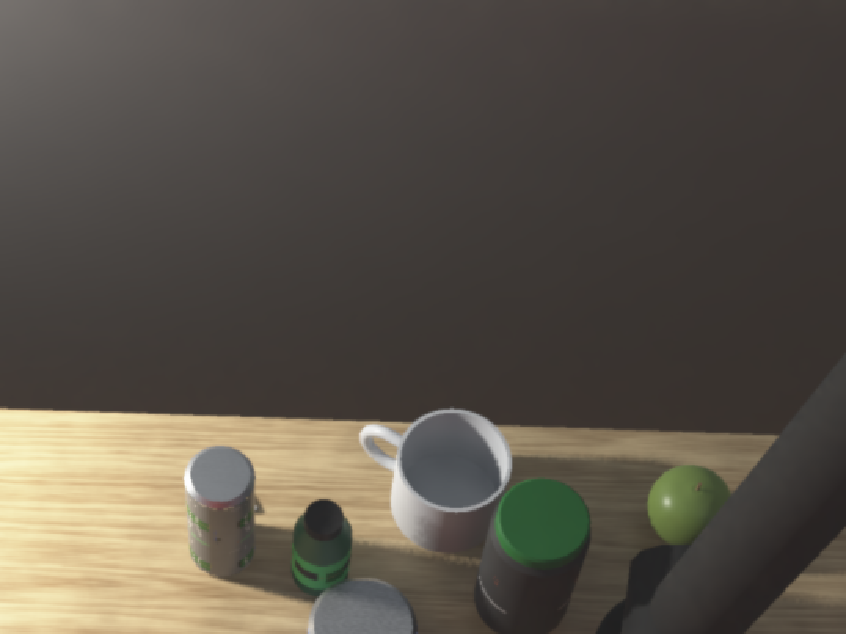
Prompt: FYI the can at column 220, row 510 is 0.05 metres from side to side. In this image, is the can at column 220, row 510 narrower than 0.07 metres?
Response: yes

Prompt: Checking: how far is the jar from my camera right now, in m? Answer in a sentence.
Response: The depth is 1.51 metres.

